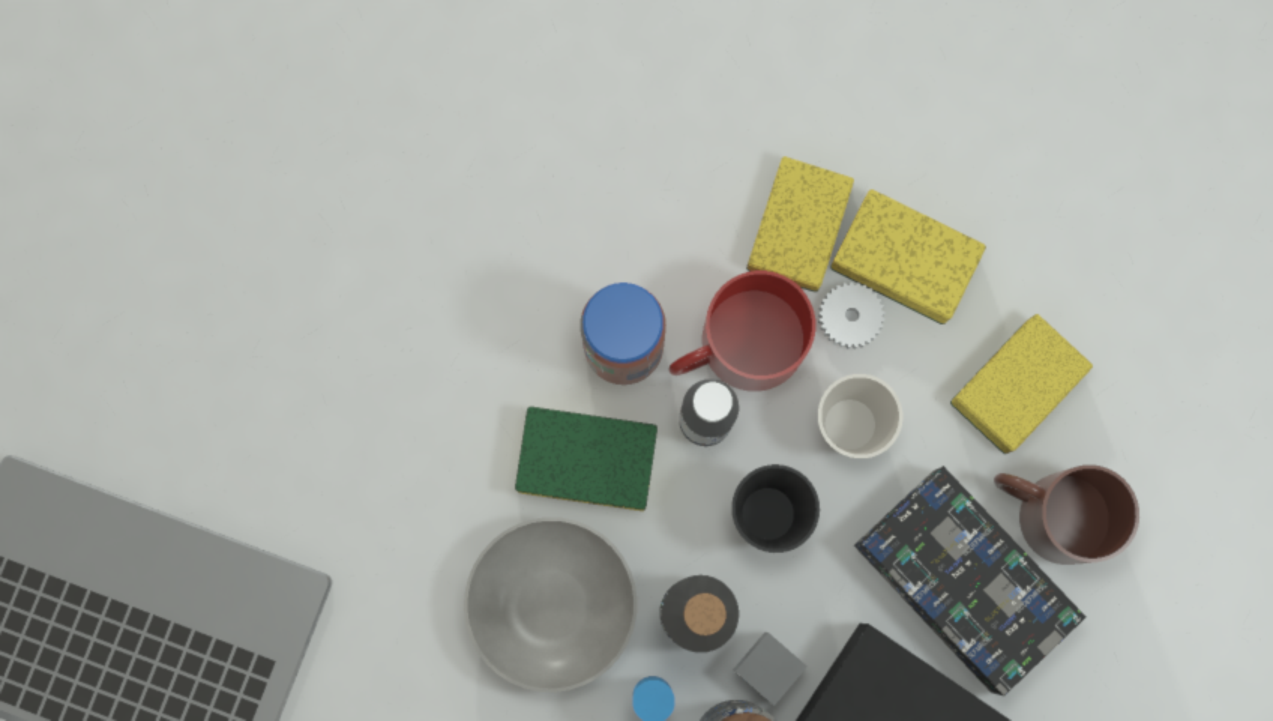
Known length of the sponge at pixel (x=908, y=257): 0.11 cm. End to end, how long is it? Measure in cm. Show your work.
0.11 cm can't be right, so I'll go by the picture.
Depth ≈ 158.4 cm
Opposite edges: (850, 229), (968, 286)
Span in pixels = √((968 - 850)² + (286 - 229)²) = 131 px
Focal length ≈ 1860 px
Real span = depth × span in pixels / focal length = 158.4 × 131 / 1860 = 11.2 cm
